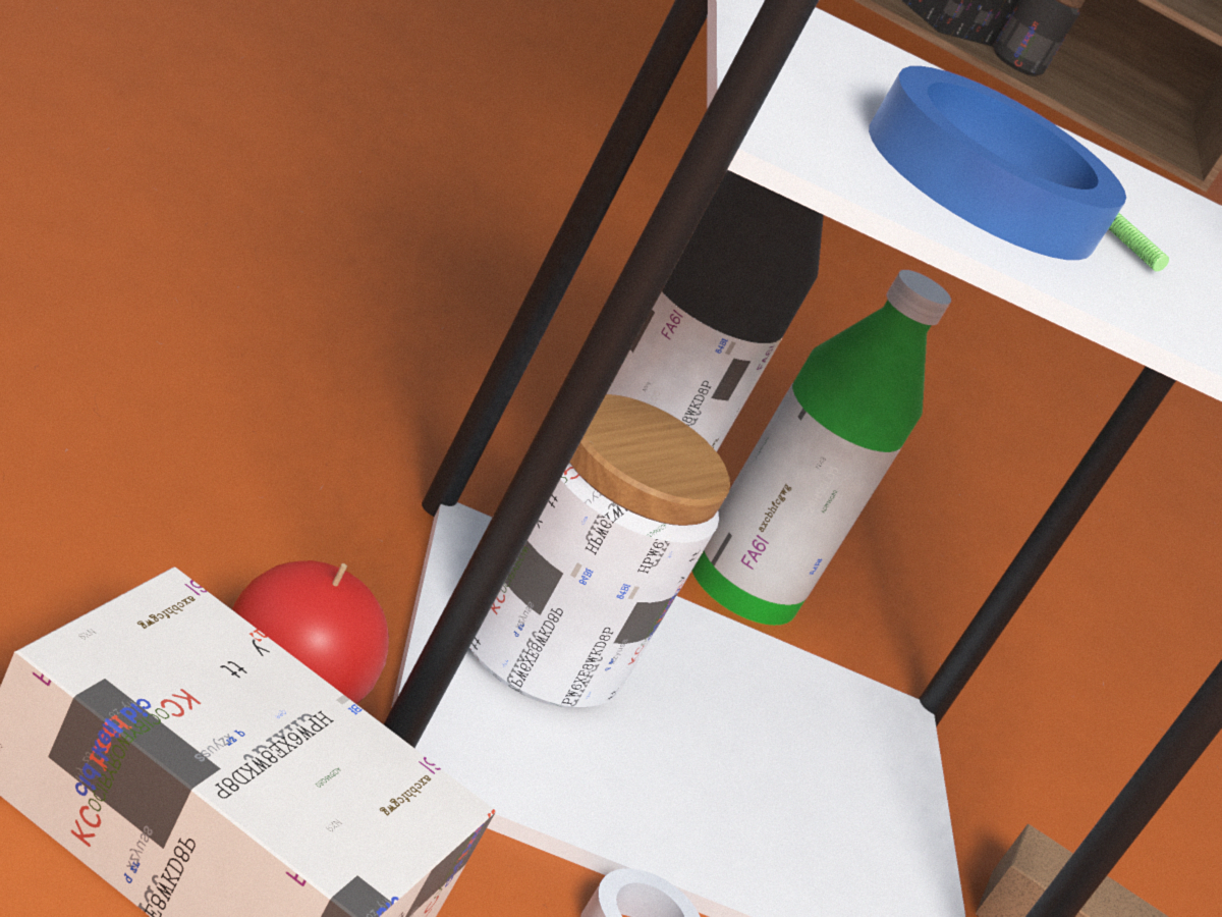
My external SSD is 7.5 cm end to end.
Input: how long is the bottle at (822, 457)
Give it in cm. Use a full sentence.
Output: Along its longest axis, the bottle at (822, 457) measures 20.6 cm.
